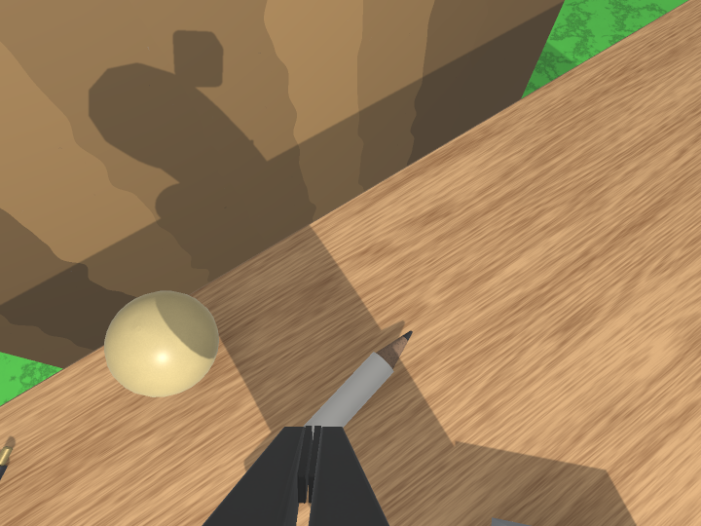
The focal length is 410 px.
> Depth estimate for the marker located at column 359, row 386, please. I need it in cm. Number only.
26.4
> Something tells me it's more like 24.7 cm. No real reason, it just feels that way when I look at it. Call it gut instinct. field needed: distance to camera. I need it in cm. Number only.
26.4
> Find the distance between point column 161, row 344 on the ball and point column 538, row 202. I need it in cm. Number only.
29.8
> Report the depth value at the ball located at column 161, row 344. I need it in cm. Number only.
23.4
